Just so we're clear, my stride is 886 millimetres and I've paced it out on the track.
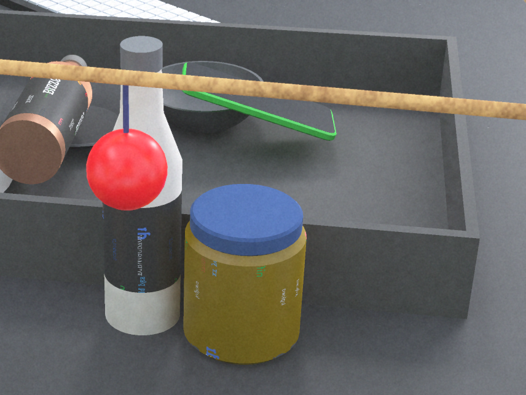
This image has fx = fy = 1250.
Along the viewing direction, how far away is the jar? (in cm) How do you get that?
Physical span ≈ 8.7 cm
Edge pixels: (184, 272), (303, 276)
Apparent span = √((303 − 184)² + (276 − 272)²) = 119 px
Depth = focal length × physical span ÷ apparent span = 1250 × 8.7 ÷ 119 = 91.4 cm
